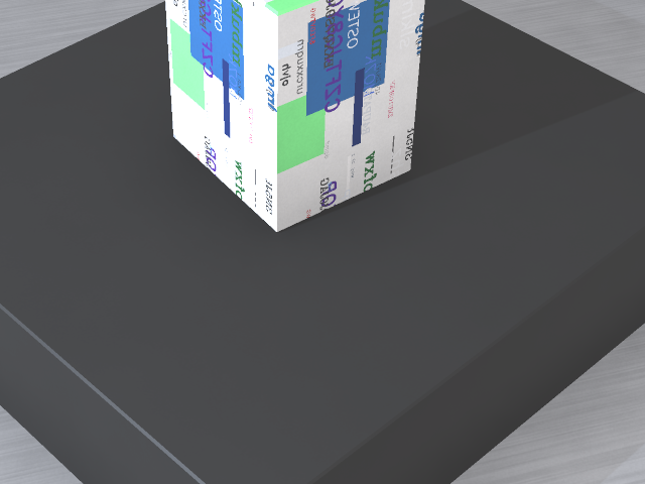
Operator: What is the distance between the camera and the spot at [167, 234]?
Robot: 18.6 inches.
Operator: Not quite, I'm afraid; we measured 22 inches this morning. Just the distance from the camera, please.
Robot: 22 inches.
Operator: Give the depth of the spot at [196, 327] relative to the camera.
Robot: 20.4 inches.
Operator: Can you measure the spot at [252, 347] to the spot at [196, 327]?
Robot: 1 inch.
